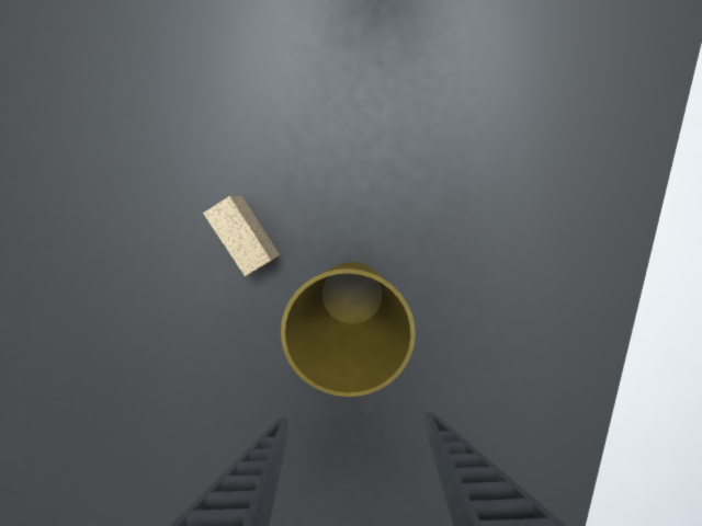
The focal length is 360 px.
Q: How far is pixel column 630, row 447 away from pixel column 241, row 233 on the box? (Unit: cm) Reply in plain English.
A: I get 160.2 cm.
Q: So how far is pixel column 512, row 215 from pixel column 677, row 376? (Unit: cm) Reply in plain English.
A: Approximately 137.8 cm.
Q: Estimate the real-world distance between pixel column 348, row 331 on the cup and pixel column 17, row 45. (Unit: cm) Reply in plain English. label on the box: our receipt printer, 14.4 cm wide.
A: Just about 39.3 cm.
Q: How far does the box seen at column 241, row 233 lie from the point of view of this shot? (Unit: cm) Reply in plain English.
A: It's 30.7 cm away.
